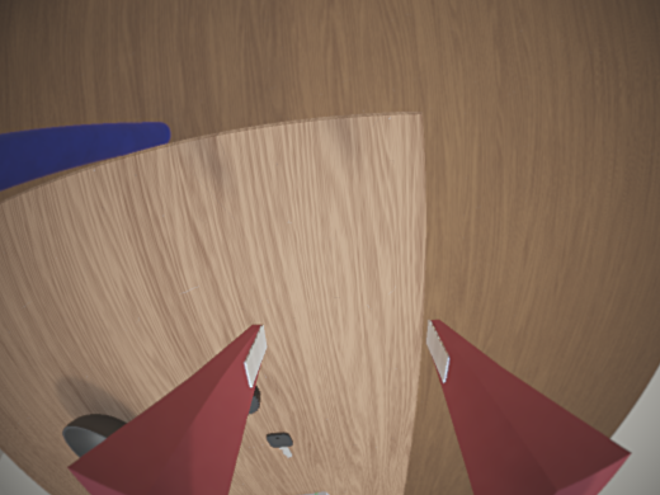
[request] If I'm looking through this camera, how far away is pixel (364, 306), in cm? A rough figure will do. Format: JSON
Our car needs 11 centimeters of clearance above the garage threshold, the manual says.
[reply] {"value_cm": 21}
